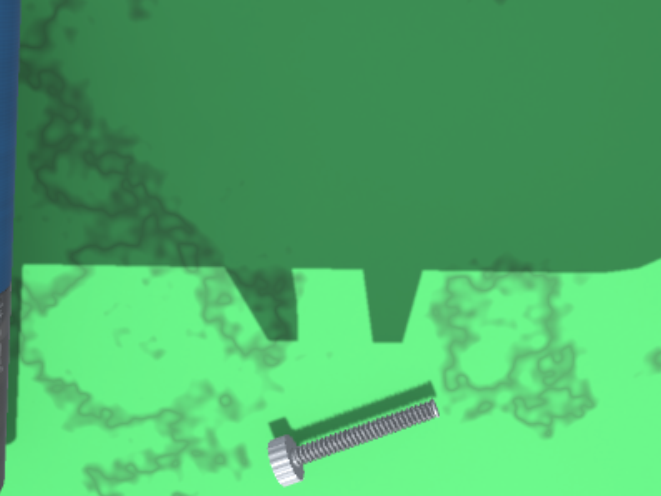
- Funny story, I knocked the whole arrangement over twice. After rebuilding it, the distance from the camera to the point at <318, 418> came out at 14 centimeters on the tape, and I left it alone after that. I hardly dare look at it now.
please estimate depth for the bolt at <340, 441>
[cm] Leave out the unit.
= 13.6
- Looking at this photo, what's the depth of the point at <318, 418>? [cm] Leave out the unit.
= 14
